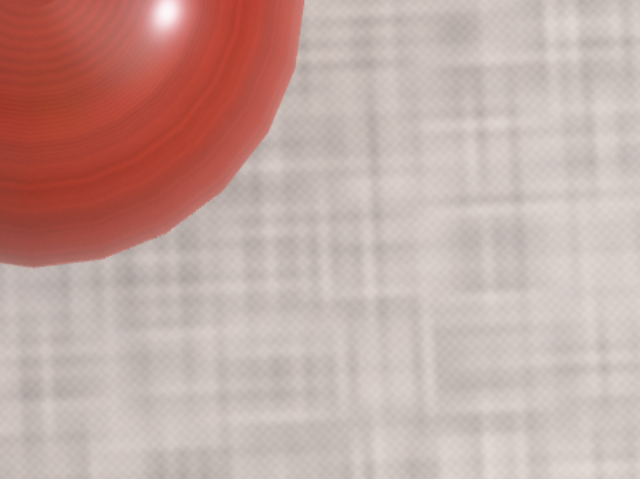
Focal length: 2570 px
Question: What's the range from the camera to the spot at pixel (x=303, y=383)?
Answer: 0.337 metres

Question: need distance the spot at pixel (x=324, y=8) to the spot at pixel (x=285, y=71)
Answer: 0.04 metres

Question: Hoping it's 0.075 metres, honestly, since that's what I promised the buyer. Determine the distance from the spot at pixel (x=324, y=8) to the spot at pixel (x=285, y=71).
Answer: 0.04 metres

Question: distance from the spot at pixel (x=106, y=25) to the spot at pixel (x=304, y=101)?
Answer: 0.064 metres

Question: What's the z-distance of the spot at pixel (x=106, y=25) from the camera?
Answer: 0.278 metres

